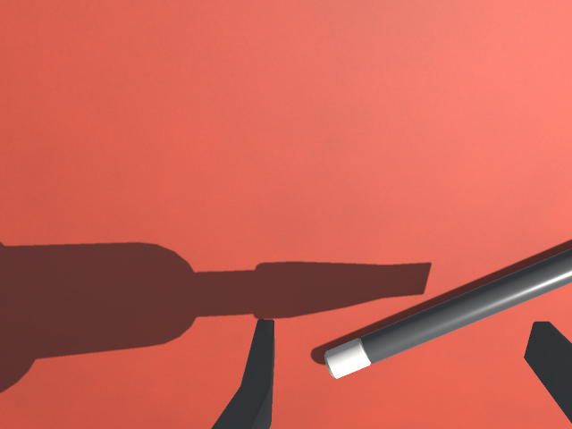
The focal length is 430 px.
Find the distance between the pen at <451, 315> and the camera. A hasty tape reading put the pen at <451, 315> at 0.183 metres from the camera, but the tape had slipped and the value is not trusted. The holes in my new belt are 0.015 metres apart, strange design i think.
0.137 metres
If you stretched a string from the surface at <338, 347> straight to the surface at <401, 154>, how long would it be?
0.069 metres
